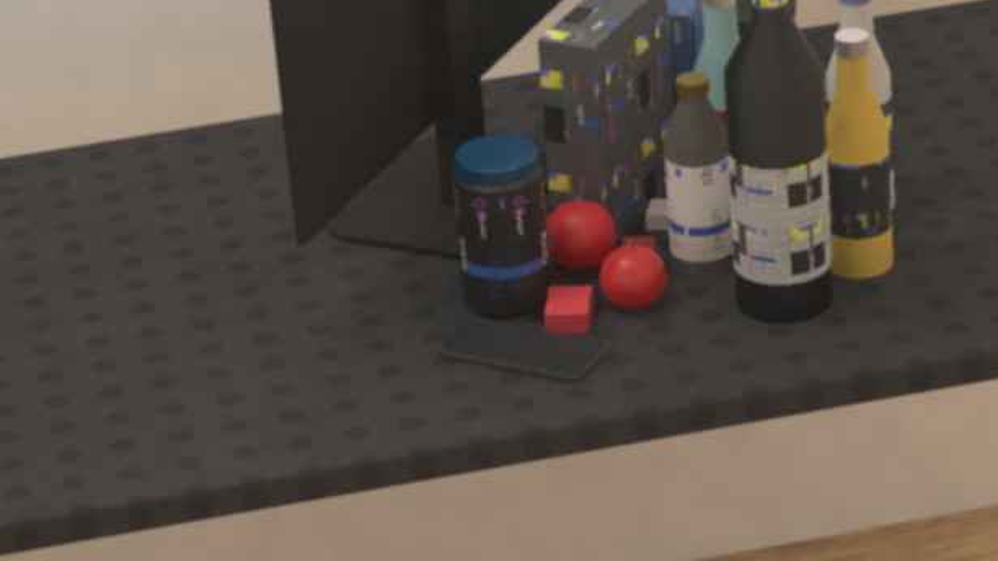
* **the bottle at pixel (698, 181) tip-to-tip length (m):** 0.19
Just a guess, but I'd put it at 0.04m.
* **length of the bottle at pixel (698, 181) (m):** 0.19
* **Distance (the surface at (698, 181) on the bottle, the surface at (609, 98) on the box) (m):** 0.13
